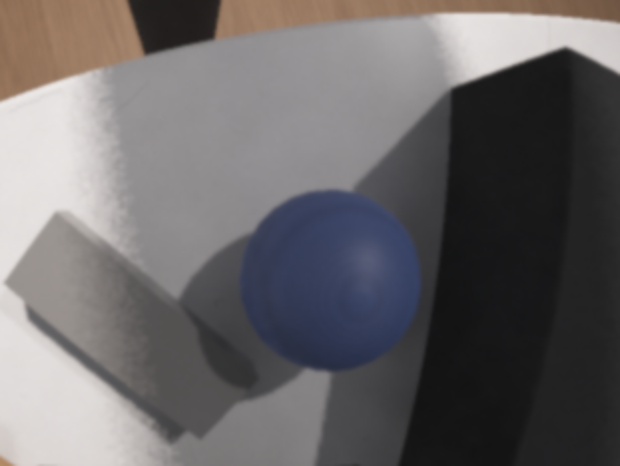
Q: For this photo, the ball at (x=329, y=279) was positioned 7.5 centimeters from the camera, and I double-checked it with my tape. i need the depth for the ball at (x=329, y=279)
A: 7.5 centimeters
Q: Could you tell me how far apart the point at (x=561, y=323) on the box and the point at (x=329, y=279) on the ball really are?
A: around 4.4 centimeters
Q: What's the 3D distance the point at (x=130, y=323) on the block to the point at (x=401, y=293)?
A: around 5.5 centimeters
